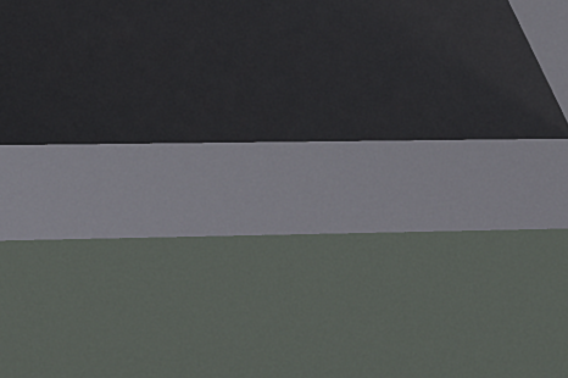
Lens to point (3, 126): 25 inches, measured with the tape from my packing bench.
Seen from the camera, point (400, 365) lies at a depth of 17.4 inches.
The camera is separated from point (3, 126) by 25 inches.
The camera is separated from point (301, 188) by 16.8 inches.
